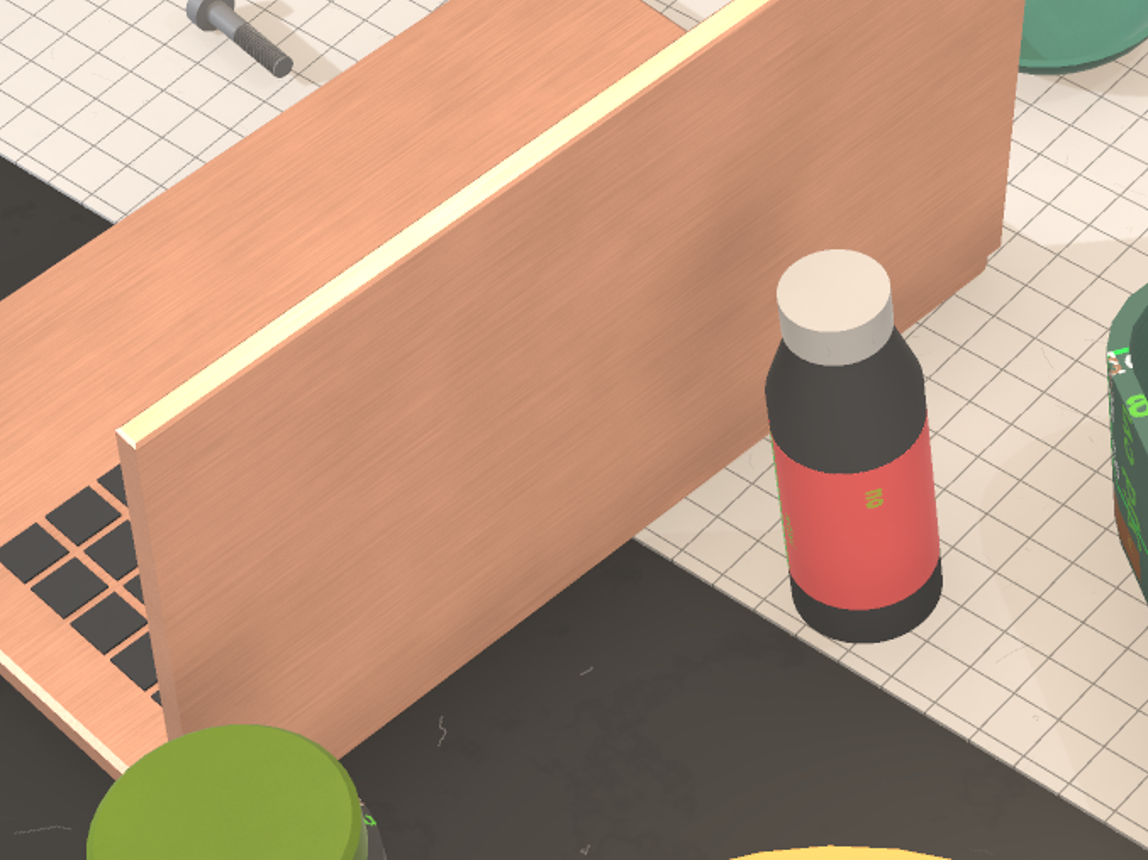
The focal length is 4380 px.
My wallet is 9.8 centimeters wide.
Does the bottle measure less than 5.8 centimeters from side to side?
Yes.
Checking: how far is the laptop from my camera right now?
About 110.9 centimeters from the camera.
